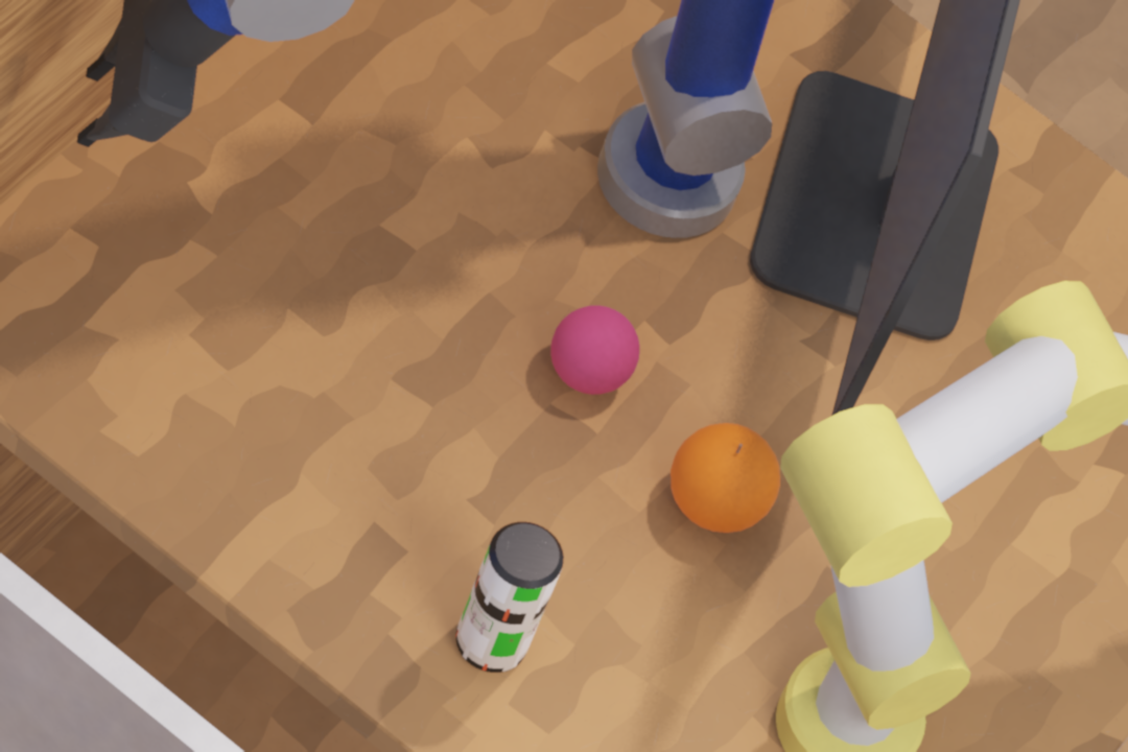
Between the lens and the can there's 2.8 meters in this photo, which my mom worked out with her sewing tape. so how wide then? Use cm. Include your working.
Depth = 280.0 cm (your figure)
Endpoints: (474, 582), (543, 611)
Size in pixels = √((543 - 474)² + (611 - 582)²) = 75 px
Focal length ≈ 4040 px
True size = depth × size in pixels / focal length = 280.0 × 75 / 4040 = 5.2 cm
